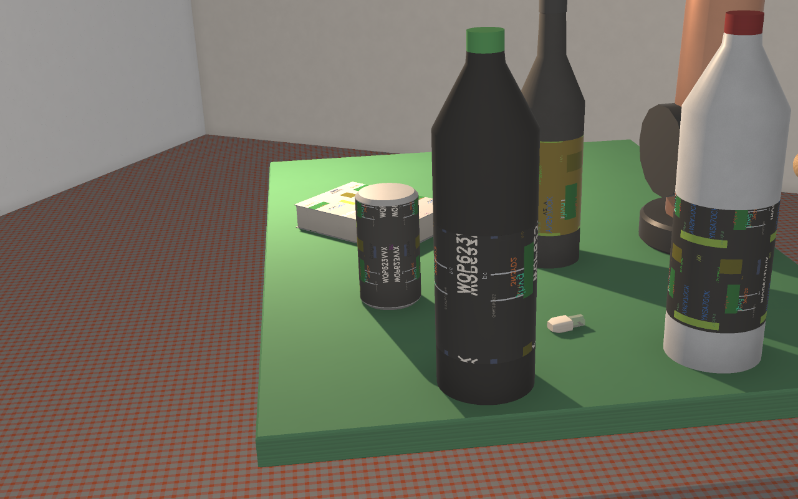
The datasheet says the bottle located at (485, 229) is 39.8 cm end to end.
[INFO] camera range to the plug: 117.1 cm.
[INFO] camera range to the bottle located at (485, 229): 94.7 cm.
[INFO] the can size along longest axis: 16.7 cm.
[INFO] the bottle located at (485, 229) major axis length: 39.8 cm.
